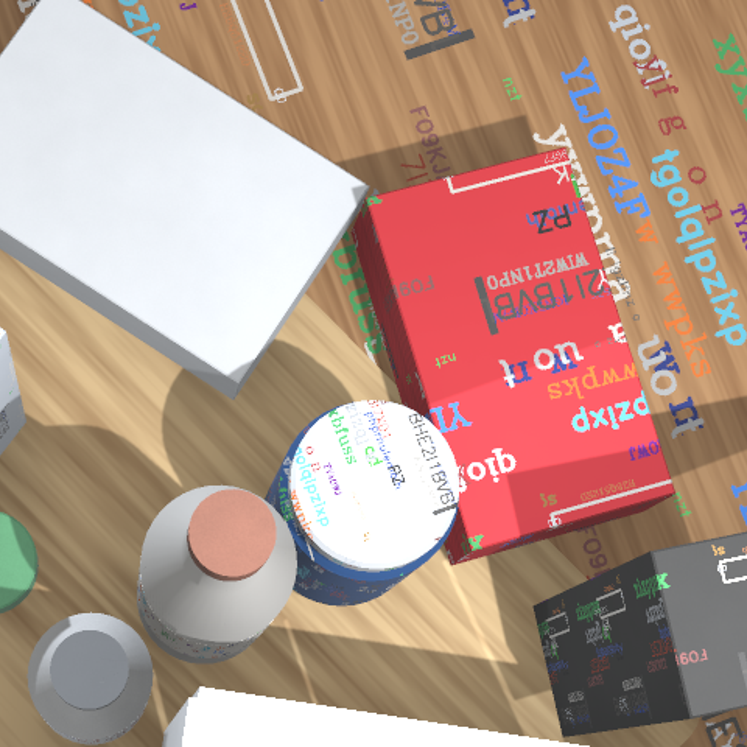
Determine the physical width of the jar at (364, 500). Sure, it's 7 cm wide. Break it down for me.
Real size = 7.0 cm (your figure)
No estimate is needed, so the answer is 7.0 cm.
